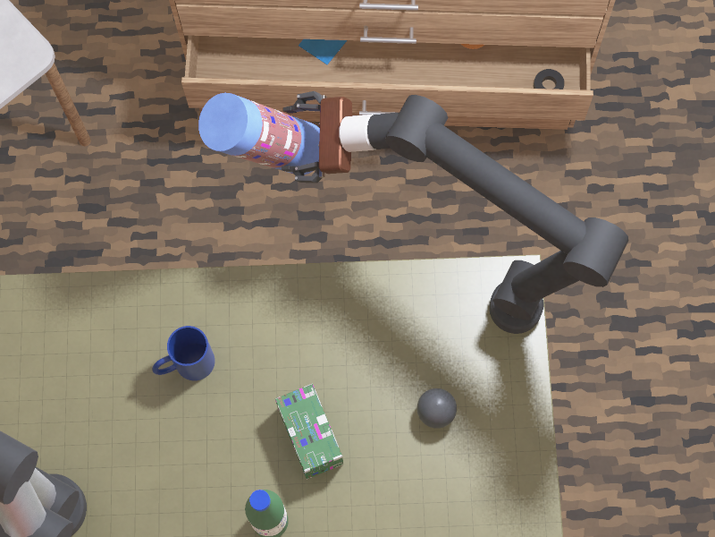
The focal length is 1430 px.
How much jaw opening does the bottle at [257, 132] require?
roughly 0.09 metres
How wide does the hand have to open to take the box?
roughly 0.07 metres
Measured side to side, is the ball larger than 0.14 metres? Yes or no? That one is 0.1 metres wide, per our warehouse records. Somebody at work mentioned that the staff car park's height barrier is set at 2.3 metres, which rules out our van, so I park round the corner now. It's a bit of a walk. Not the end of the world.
no
